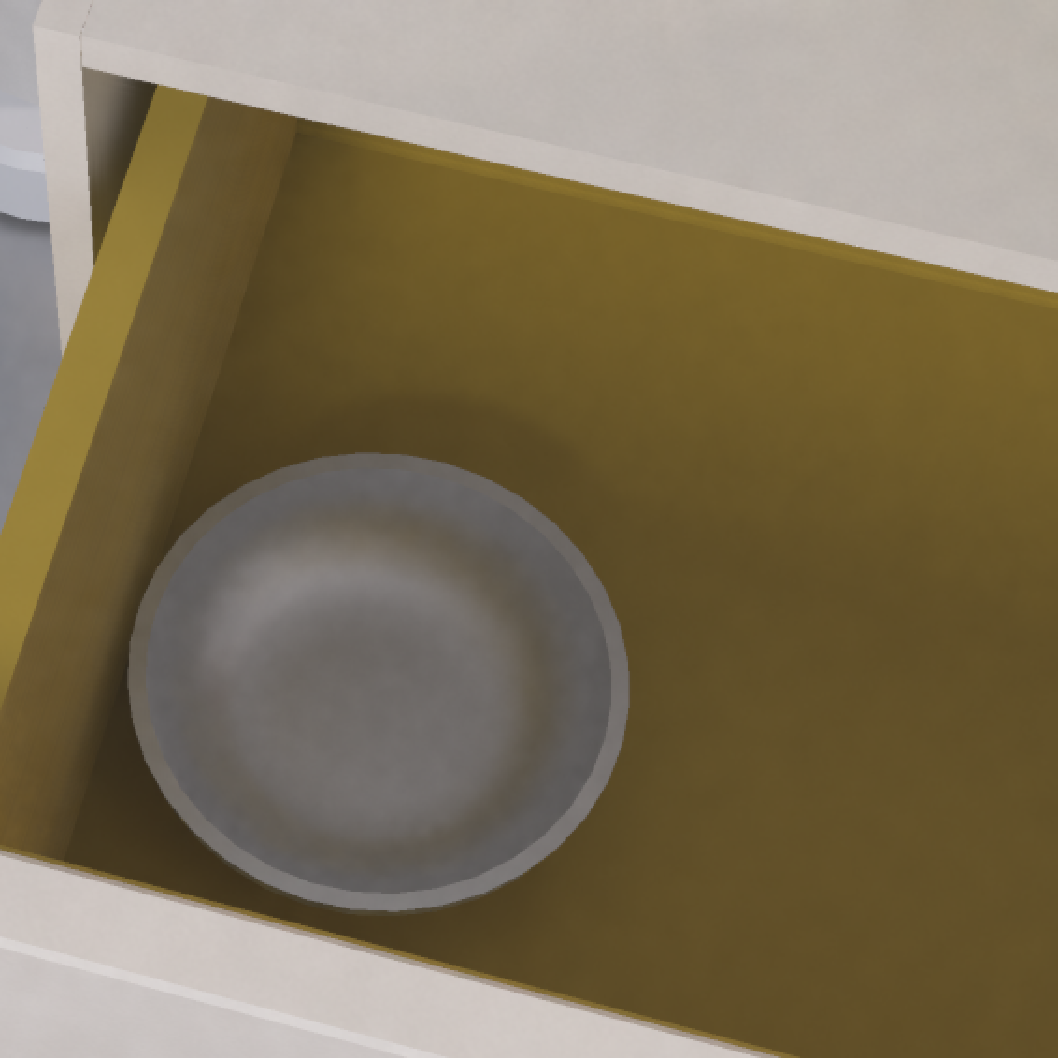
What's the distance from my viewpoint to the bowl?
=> Around 444mm.
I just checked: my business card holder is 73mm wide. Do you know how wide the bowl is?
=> It measures about 84mm.
